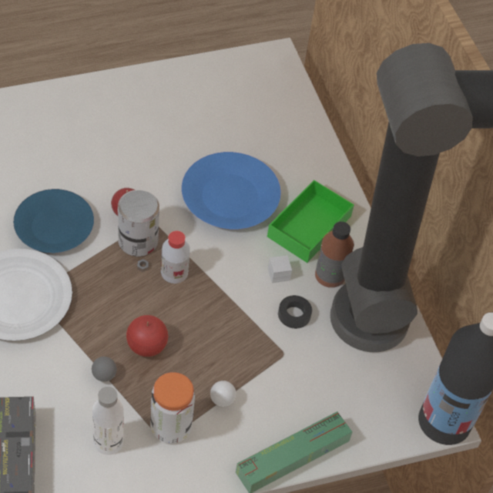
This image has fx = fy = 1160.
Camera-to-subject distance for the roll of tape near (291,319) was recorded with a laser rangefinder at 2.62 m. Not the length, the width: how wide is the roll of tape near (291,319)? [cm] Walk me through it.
Distance from the camera: about 262.0 cm (given)
Edge pixels: (278, 311), (311, 311)
Size in the image = 311 - 278 = 33 px
Real size = distance from the camera * size in the image / focal length = 262.0 * 33 / 1160 = 7.5 cm
